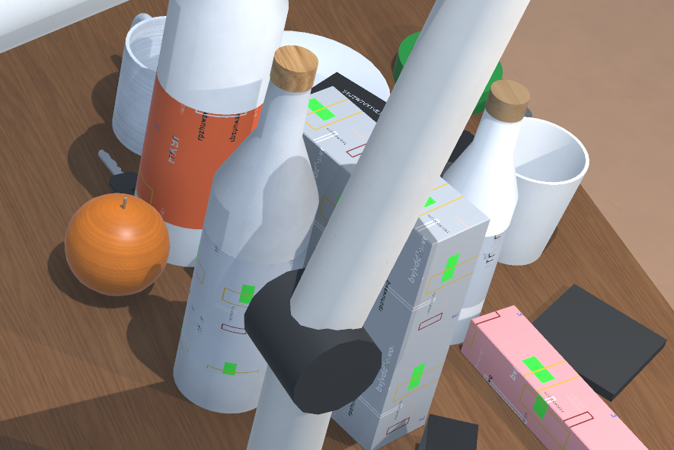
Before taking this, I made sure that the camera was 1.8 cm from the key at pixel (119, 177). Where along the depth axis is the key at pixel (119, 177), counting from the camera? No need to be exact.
That 1.8 cm doesn't fit this picture. I'd estimate 1.8 meters.
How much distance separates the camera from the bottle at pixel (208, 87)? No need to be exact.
roughly 1.6 meters
